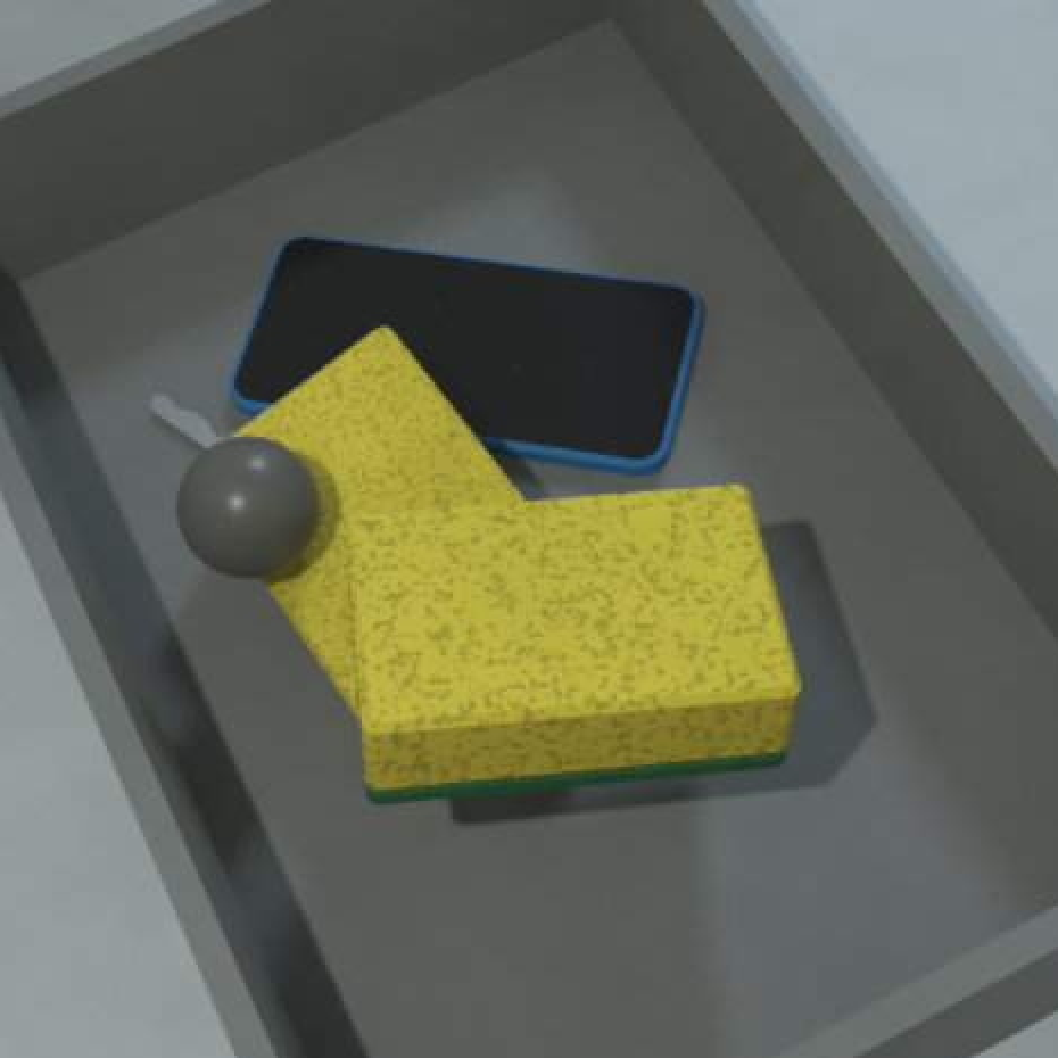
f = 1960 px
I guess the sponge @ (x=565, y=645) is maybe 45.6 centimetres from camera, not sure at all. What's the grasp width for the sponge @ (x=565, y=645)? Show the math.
Distance ≈ 49.9 cm
Endpoints: (561, 498), (587, 783)
Apparent size = √((587 − 561)² + (783 − 498)²) = 286 px
Physical size = distance × apparent size / focal length = 49.9 × 286 / 1960 = 7.3 cm
